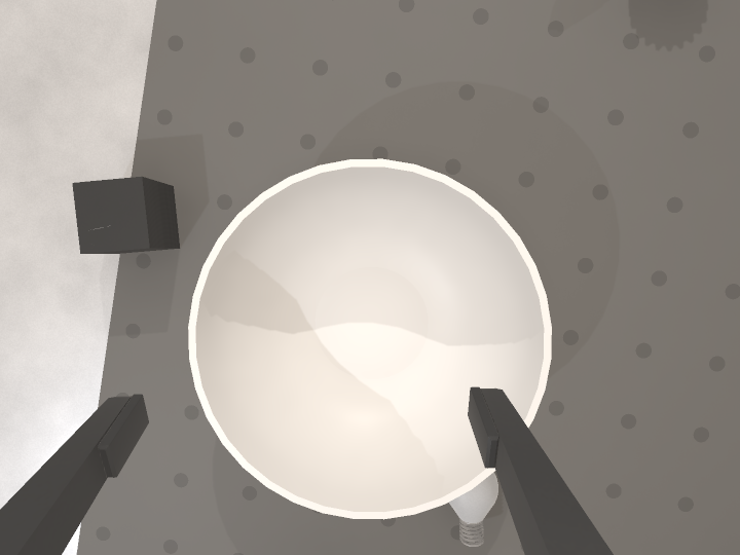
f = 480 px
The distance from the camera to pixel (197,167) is 24.4 cm.
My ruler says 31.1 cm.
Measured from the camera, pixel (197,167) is 31.1 cm away.
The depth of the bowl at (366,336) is 30.8 cm.
